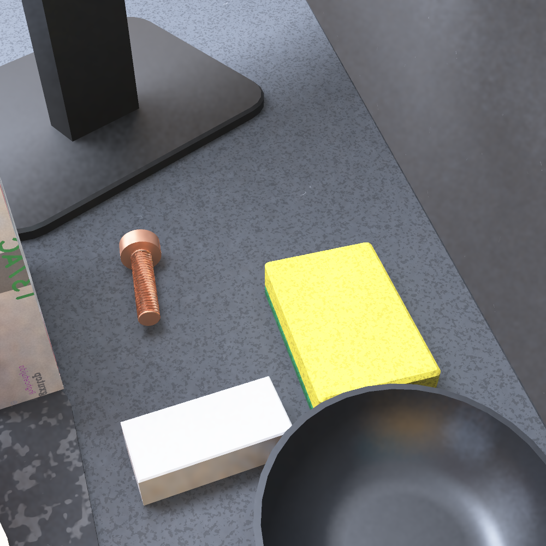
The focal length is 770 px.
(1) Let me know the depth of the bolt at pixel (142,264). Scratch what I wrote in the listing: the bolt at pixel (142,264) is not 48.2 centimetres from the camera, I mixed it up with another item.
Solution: 42.2 centimetres
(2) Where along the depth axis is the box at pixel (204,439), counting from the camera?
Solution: 34.1 centimetres
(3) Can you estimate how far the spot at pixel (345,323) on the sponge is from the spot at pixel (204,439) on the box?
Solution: 9.3 centimetres
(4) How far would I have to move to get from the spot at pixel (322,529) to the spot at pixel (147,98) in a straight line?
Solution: 33.4 centimetres
